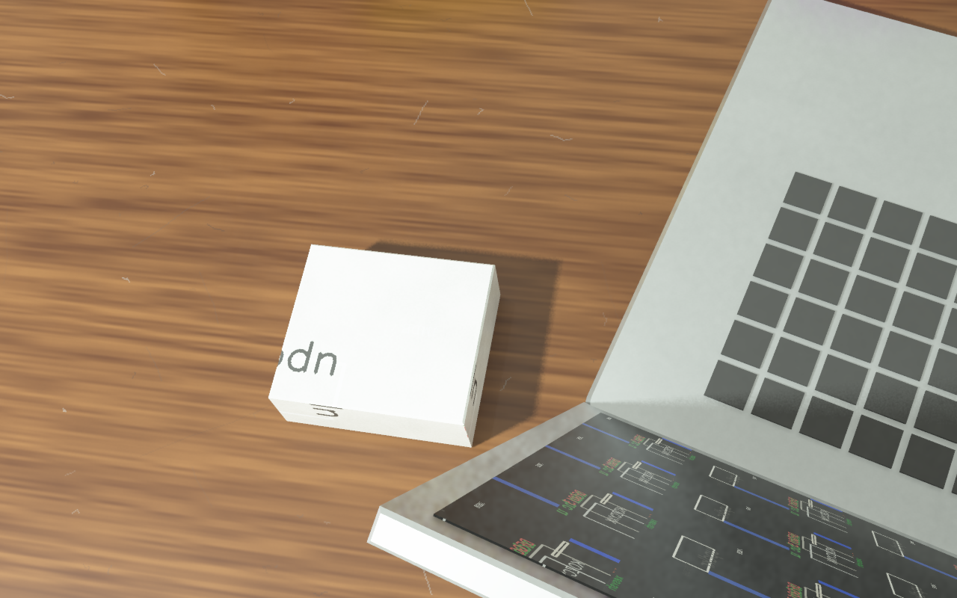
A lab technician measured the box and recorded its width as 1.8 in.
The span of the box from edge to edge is 1.8 in.
